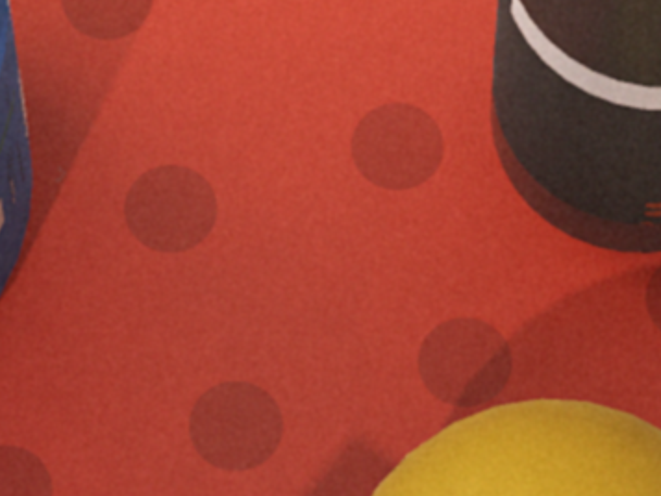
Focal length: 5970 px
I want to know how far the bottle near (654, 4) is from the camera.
34.7 inches.

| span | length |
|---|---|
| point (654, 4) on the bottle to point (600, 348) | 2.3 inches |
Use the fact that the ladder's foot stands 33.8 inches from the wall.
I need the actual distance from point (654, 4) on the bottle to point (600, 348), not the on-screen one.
2.3 inches.

